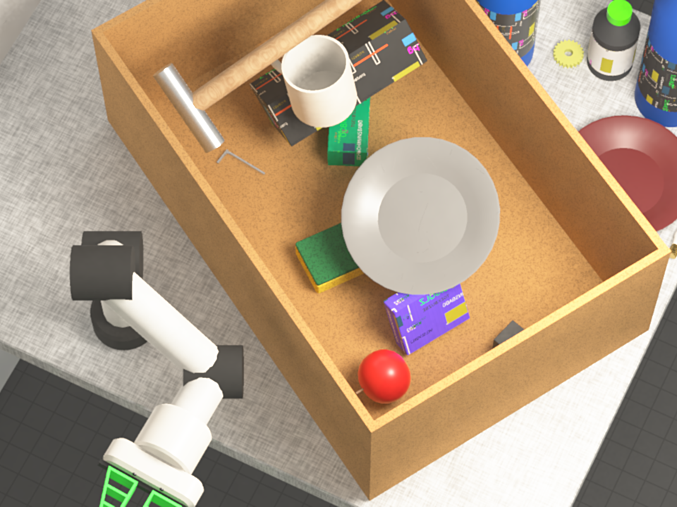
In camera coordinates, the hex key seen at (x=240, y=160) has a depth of 298 cm.
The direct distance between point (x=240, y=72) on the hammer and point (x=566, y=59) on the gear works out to 46 cm.
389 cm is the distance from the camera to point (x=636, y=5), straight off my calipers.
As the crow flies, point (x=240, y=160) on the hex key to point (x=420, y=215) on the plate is 26 cm.
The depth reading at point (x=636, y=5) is 389 cm.
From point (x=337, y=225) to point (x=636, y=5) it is 115 cm.
